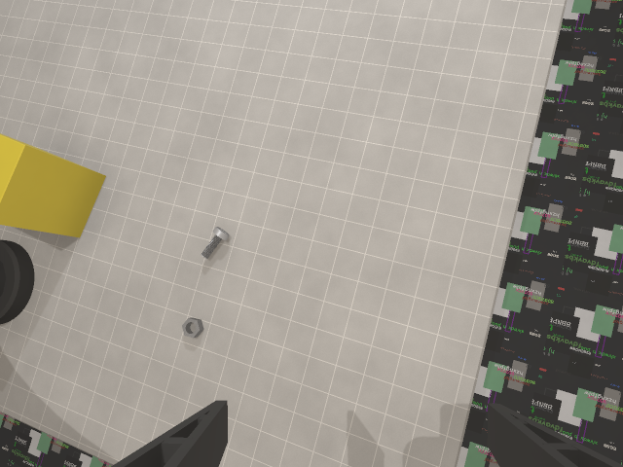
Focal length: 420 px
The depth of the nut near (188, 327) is 0.386 m.
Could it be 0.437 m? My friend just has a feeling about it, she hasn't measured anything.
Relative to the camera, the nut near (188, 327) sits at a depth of 0.386 m.
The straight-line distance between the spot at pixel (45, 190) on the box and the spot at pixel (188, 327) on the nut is 0.178 m.
